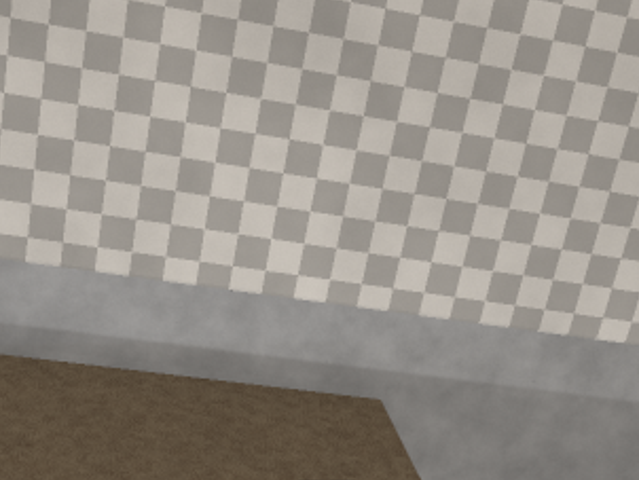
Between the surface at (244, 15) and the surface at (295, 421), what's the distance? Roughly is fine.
75 centimeters.
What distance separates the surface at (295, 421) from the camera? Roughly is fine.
104 centimeters.
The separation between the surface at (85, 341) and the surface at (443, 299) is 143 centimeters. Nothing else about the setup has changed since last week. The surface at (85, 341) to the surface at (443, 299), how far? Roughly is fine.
143 centimeters.
